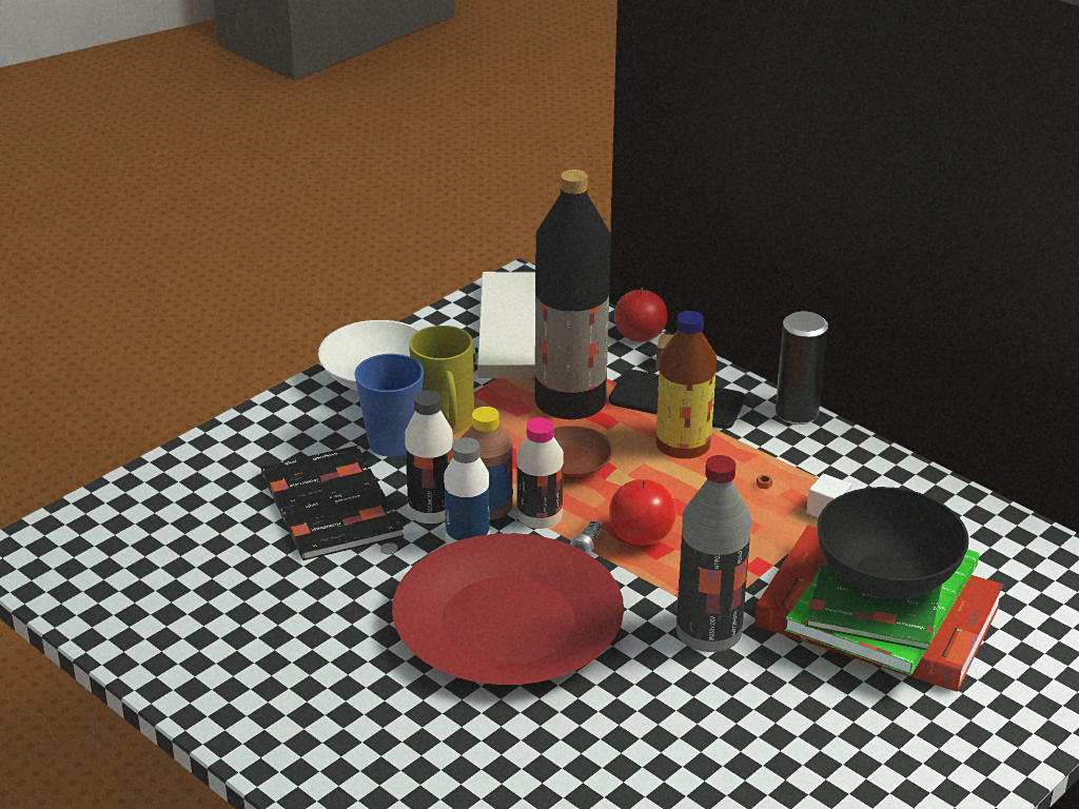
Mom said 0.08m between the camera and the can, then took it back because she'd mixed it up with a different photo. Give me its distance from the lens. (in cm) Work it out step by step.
True size ≈ 5.2 cm
Endpoints: (778, 365), (822, 370)
Size in the image = sqrt((822 - 778)^2 + (370 - 365)^2) = 44 px
Focal length ≈ 1970 px
Depth = focal length * true size / size in the image = 1970 * 5.2 / 44 = 232.8 cm
